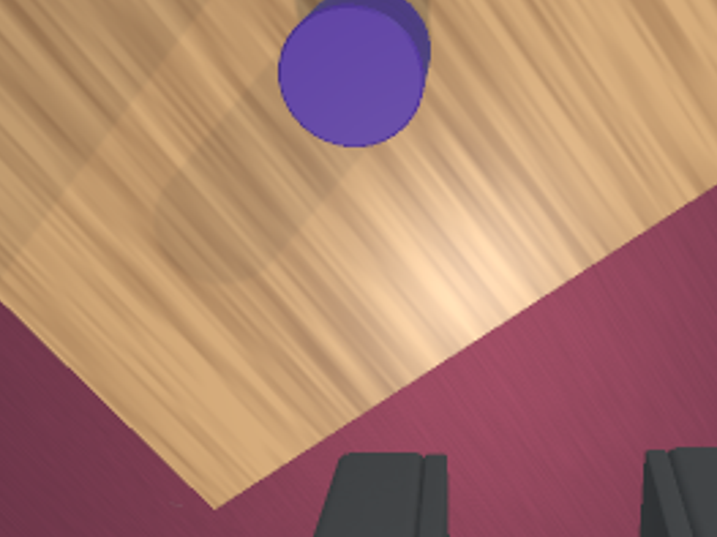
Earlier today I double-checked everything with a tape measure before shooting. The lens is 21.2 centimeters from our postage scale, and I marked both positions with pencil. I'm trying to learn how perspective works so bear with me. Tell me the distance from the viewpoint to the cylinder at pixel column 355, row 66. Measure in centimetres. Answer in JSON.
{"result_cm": 22.4}
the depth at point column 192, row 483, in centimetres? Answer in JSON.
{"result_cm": 32.1}
